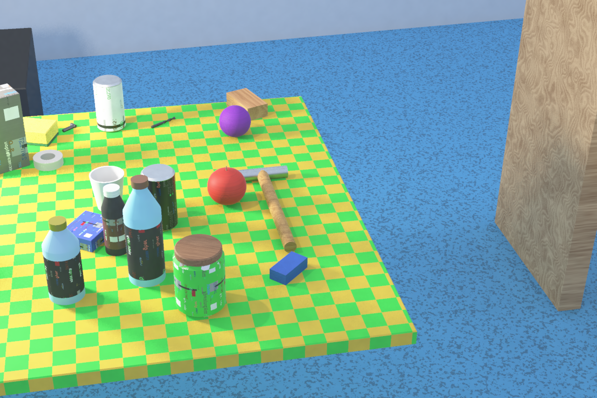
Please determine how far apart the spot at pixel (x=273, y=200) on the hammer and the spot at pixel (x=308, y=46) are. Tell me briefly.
Estimated: 305 cm.

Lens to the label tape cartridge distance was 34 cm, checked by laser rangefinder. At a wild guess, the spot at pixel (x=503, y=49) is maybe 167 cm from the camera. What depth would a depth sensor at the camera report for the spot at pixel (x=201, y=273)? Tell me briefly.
That's 160 cm.

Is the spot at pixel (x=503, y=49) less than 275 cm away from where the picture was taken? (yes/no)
no

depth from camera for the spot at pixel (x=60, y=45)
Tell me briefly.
The spot at pixel (x=60, y=45) sits about 467 cm away.

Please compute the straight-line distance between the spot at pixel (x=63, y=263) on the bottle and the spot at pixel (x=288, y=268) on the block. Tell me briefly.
Close to 40 cm.

